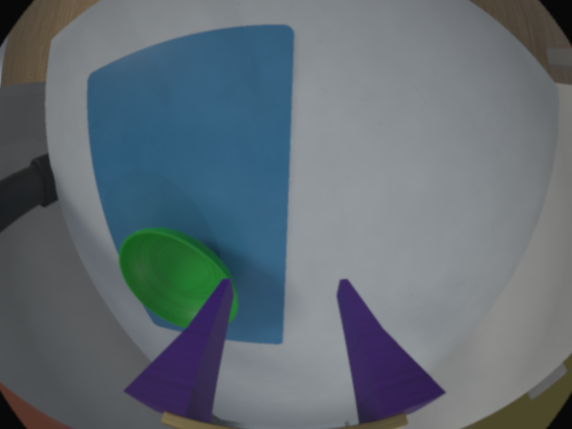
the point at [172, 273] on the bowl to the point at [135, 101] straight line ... 21 centimeters.
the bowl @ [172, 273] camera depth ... 23.6 centimeters.
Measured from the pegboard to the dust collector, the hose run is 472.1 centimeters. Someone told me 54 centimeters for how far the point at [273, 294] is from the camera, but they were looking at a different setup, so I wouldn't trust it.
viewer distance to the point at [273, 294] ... 25 centimeters.
